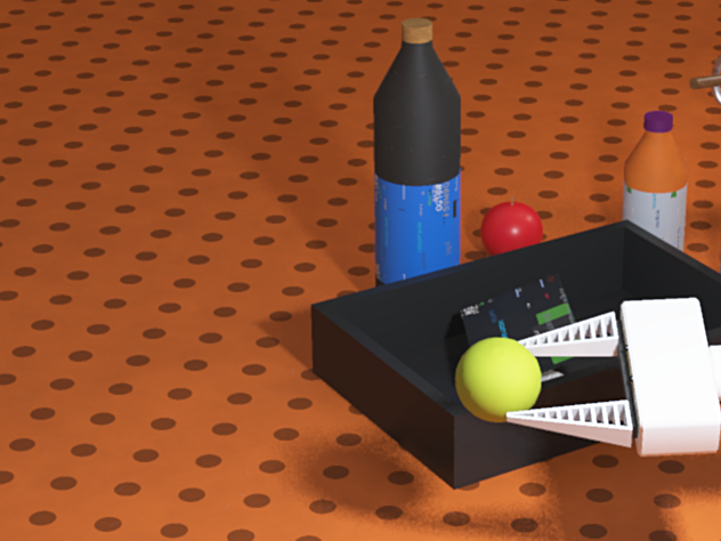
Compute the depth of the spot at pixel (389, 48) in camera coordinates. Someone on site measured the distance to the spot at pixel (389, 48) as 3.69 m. 3.69 m
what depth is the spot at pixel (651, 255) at around 2.75 m
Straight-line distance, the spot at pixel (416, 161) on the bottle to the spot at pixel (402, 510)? around 0.5 m
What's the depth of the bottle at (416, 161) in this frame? around 2.65 m
